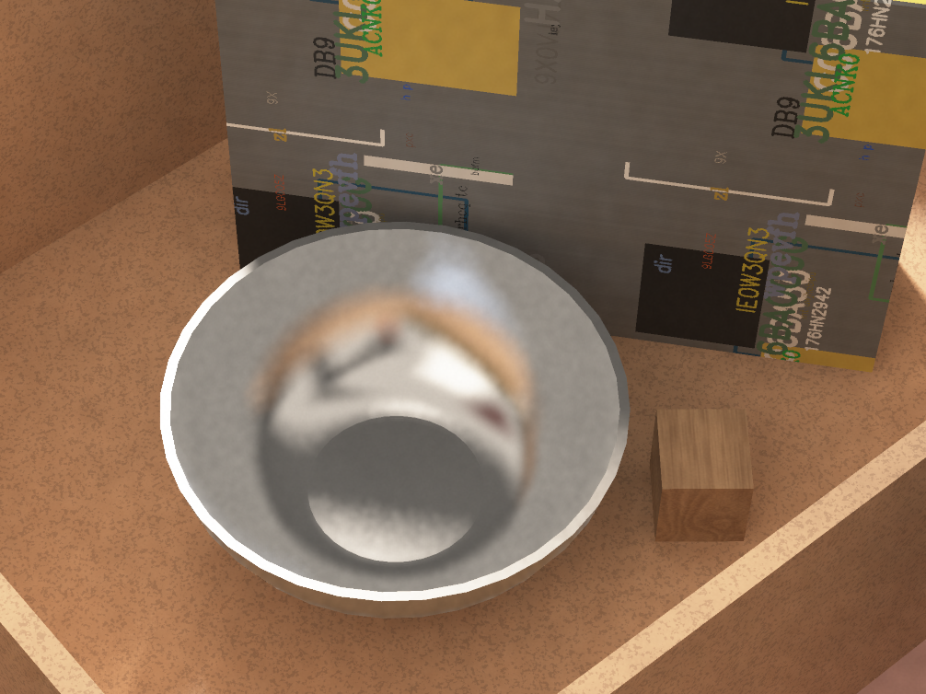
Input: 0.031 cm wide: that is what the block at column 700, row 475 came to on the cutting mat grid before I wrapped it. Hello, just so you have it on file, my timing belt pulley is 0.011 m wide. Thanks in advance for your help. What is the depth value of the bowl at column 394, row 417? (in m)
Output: roughly 0.793 m
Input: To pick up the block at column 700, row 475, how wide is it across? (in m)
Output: About 0.031 m, going by the photo. Is 0.031 cm a typo?
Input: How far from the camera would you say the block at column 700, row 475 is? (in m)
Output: roughly 0.748 m
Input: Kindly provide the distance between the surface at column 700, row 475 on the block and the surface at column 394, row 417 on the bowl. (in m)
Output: roughly 0.103 m
